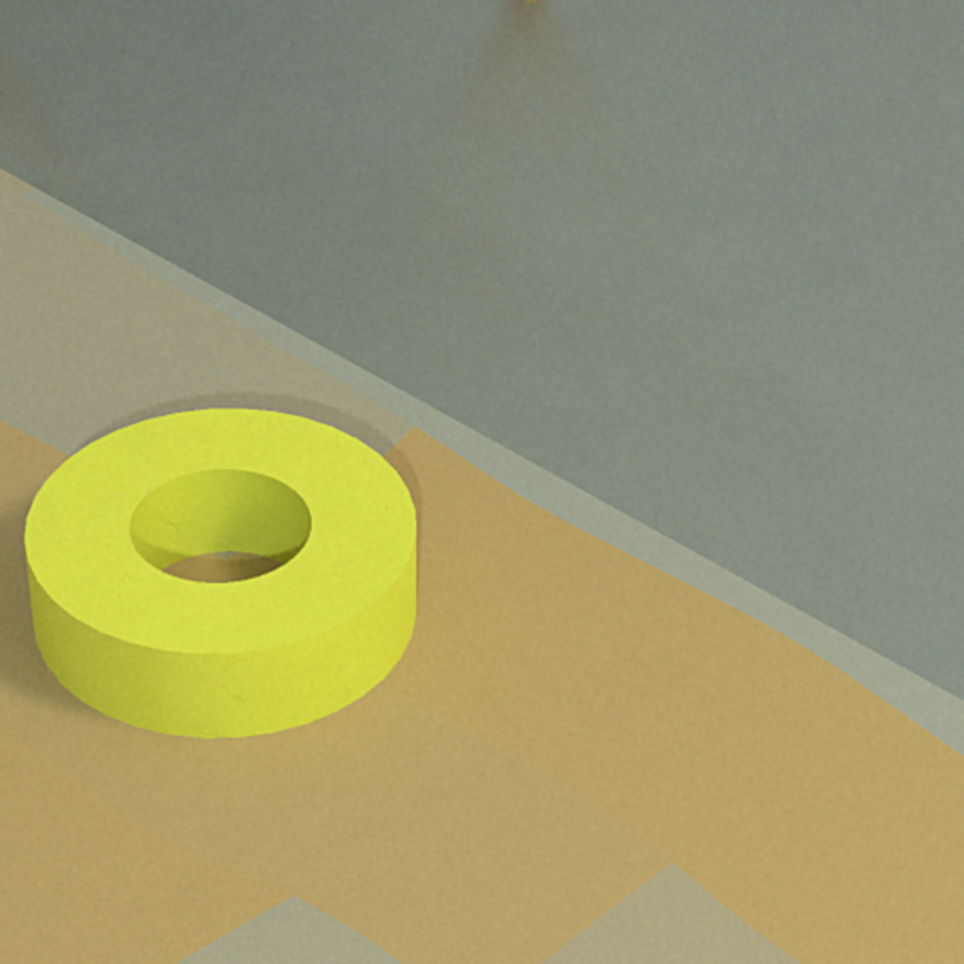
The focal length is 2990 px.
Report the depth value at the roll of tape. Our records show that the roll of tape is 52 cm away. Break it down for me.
Depth = 52.0 cm (from the question)
No estimate is needed, so the answer is 52.0 cm.
